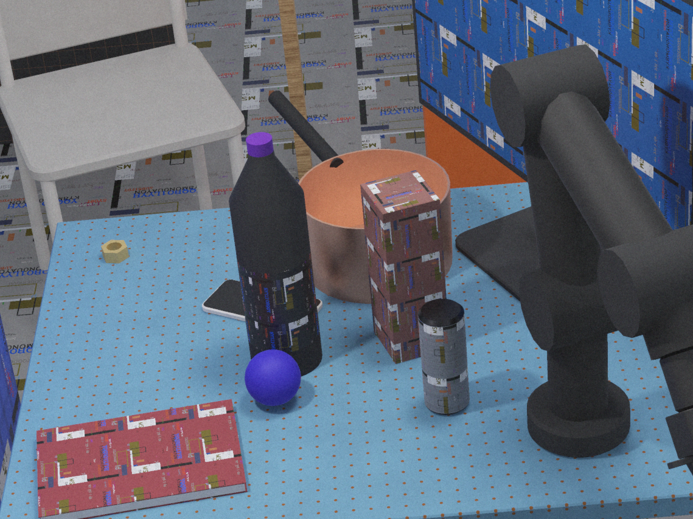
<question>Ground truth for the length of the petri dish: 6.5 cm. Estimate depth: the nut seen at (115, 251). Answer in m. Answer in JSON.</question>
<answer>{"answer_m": 2.47}</answer>
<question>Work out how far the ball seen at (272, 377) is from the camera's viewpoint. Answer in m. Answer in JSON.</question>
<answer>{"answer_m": 2.14}</answer>
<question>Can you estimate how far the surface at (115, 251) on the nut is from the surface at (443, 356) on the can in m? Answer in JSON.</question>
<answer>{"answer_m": 0.58}</answer>
